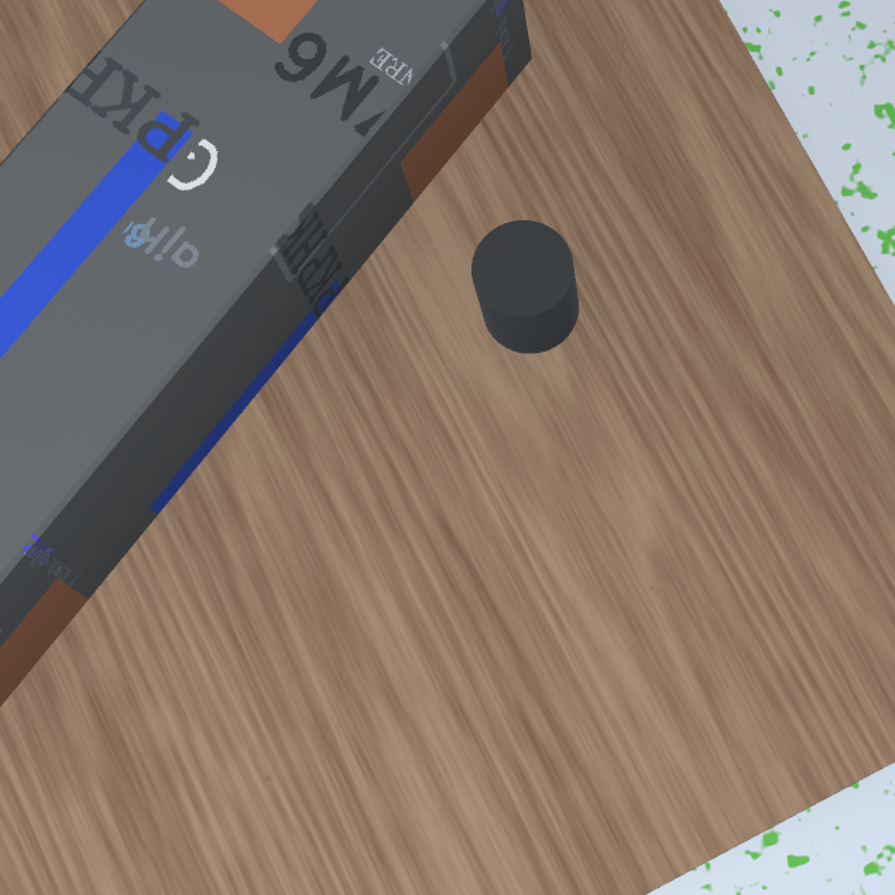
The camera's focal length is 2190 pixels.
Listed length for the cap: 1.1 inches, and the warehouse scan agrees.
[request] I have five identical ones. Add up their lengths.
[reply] 5.5 inches
